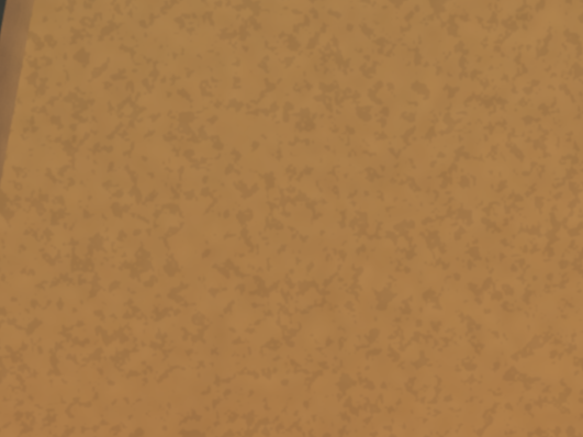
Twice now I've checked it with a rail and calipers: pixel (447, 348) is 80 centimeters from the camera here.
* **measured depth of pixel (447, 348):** 80 centimeters.
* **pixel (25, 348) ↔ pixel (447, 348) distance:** 12 centimeters.
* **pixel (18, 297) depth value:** 78 centimeters.
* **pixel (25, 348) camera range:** 79 centimeters.
